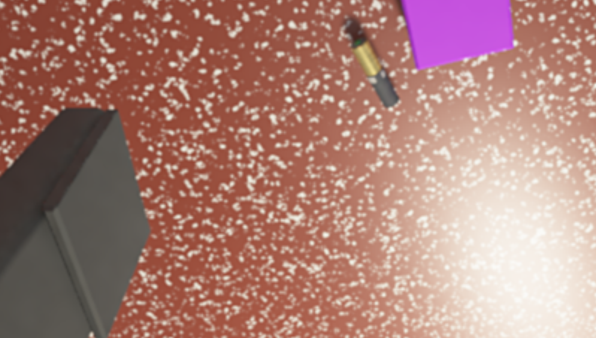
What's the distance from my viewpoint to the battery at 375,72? 12.3 inches
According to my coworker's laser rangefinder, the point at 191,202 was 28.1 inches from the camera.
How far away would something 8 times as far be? 224.8 inches
